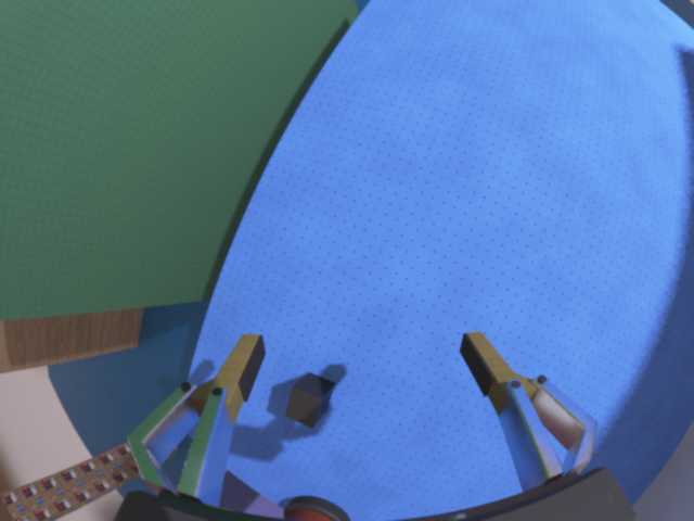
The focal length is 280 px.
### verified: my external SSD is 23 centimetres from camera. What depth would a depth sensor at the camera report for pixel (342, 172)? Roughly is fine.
About 27 centimetres.

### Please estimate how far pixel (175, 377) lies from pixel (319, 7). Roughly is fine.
About 208 centimetres.

